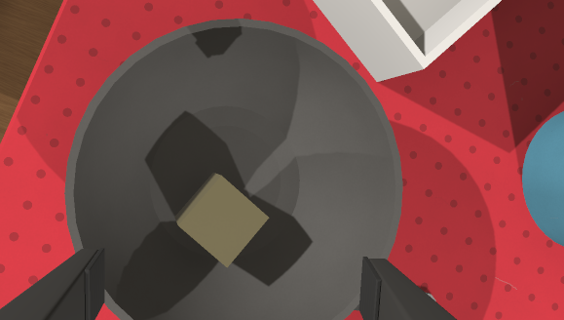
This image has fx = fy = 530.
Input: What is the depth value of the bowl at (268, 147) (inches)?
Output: Its depth is about 9.6 inches.
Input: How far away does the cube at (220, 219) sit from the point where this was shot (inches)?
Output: Close to 8.3 inches.
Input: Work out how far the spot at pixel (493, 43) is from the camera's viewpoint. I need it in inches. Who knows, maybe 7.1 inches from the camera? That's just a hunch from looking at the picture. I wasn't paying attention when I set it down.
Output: 10.8 inches or so.
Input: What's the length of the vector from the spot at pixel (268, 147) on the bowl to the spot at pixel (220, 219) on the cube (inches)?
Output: Just about 1.8 inches.
